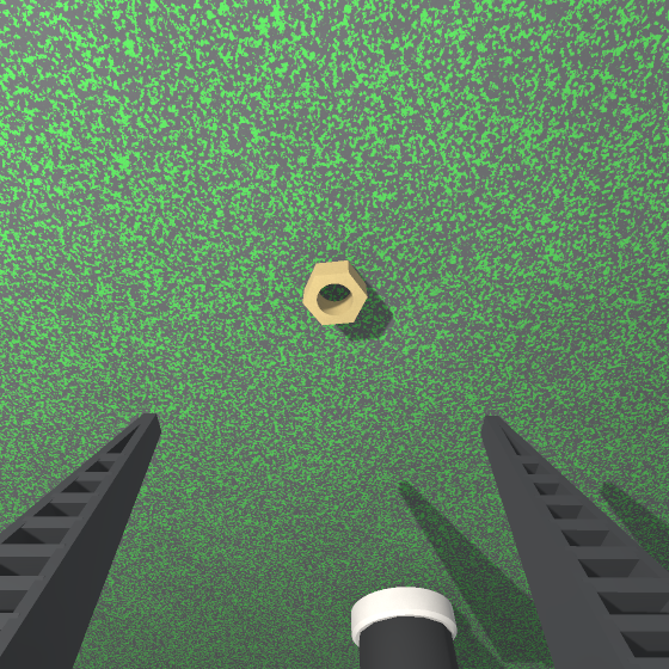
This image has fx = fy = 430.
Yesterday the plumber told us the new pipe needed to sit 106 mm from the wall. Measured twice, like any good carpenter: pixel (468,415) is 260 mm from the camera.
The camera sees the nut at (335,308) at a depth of 211 mm.
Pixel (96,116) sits 172 mm from the camera.
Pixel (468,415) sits 260 mm from the camera.
